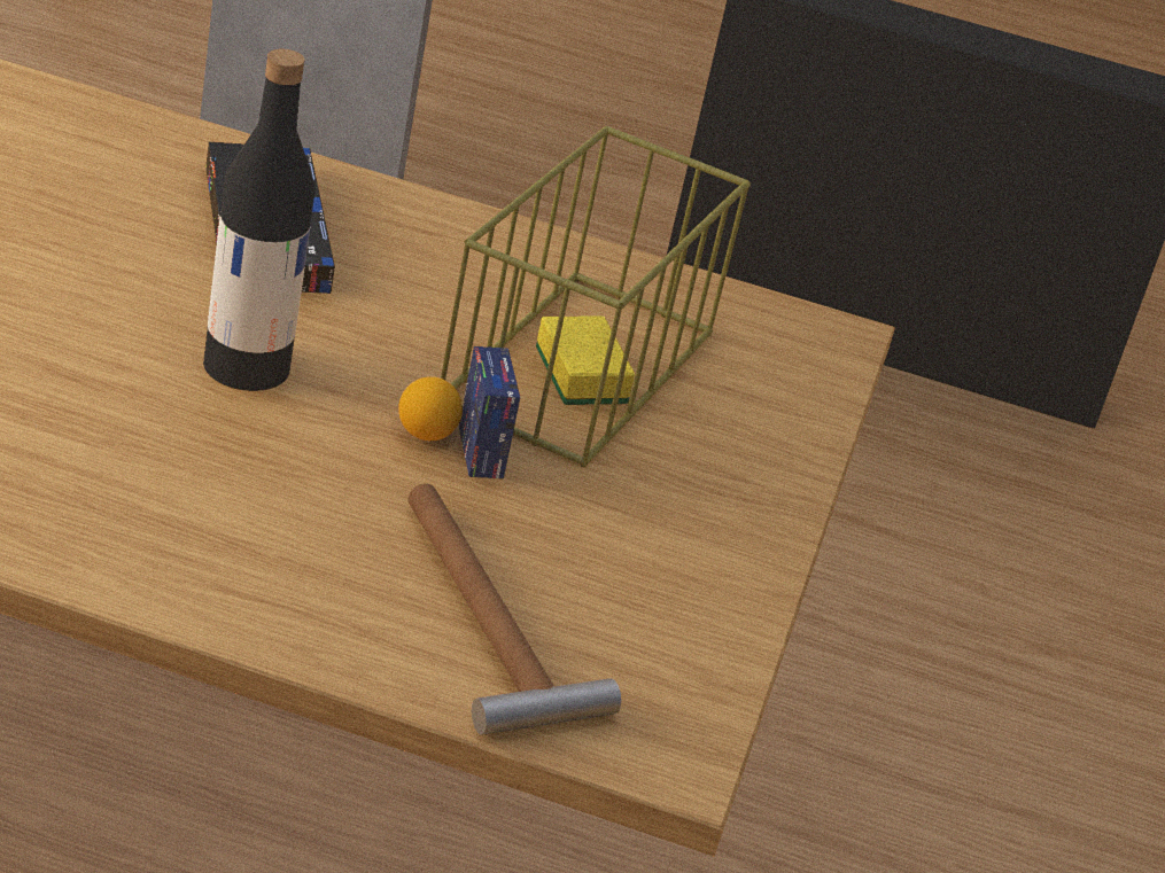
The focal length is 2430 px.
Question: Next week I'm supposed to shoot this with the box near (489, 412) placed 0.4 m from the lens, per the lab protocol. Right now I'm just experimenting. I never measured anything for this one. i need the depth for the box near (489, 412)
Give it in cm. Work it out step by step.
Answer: True span ≈ 11.0 cm
Endpoints: (477, 476), (501, 348)
Apparent span = sqrt((501 - 477)^2 + (476 - 348)^2) = 130 px
Distance = focal length * true span / apparent span = 2430 * 11.0 / 130 = 205.6 cm
